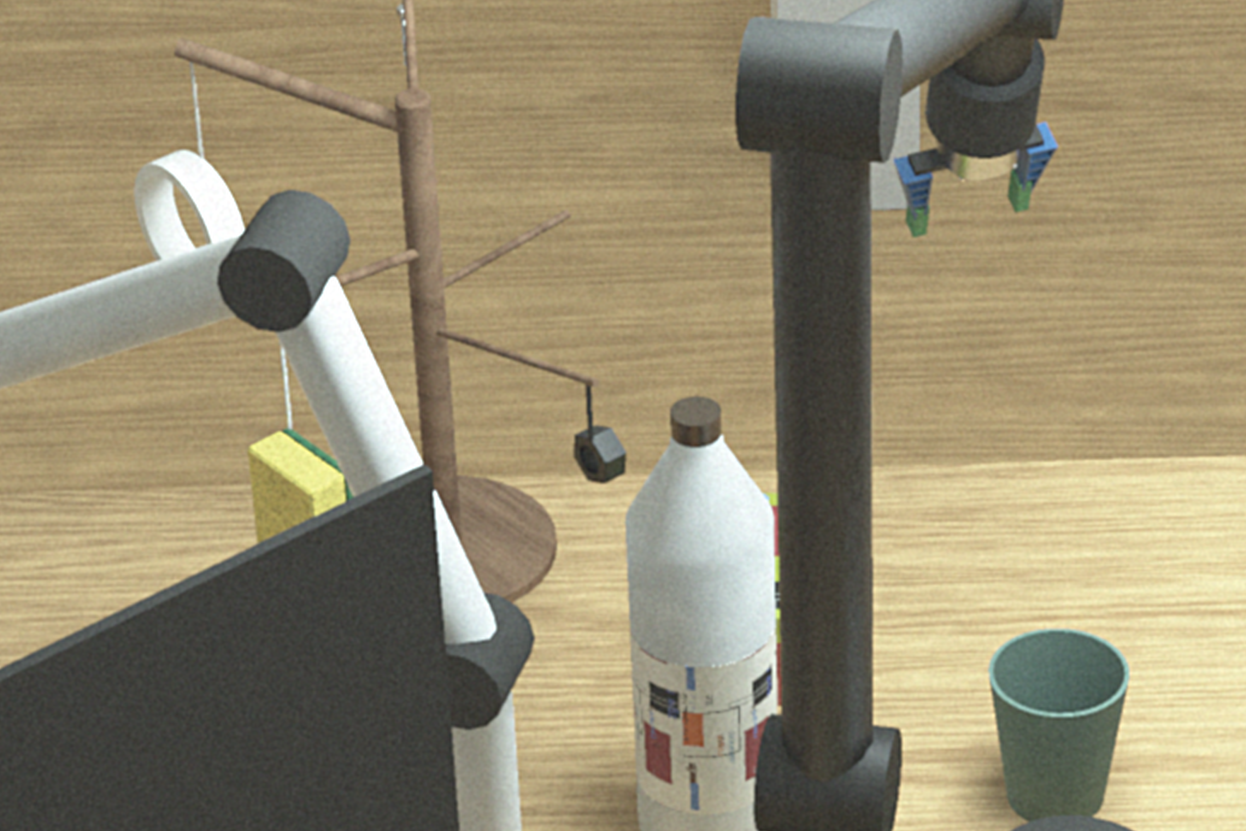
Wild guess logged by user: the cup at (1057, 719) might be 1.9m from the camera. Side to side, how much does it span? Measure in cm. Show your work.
Distance from the camera ~ 265.2 cm
Edges: (996, 728), (1120, 718)
Size in the image = sqrt((1120 - 996)**2 + (728 - 718)**2) = 124 px
Focal length ~ 4330 px
Physical size = distance from the camera * size in the image / focal length = 265.2 * 124 / 4330 = 7.6 cm
